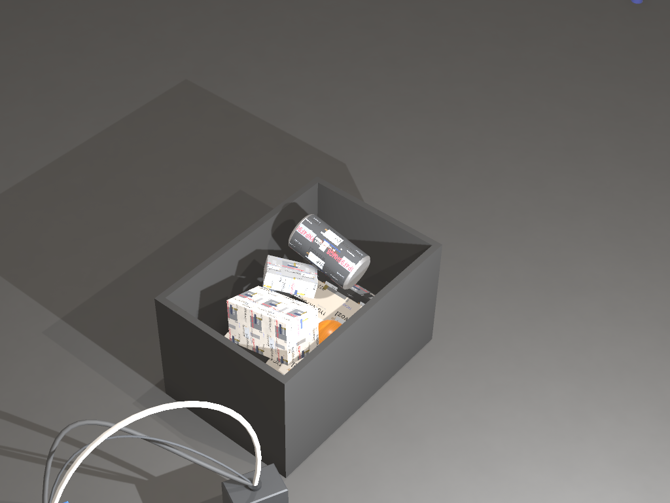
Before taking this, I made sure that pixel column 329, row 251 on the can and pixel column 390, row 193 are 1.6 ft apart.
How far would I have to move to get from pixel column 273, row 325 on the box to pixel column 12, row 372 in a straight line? roughly 1.7 ft
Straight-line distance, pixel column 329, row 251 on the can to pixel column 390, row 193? 1.6 ft
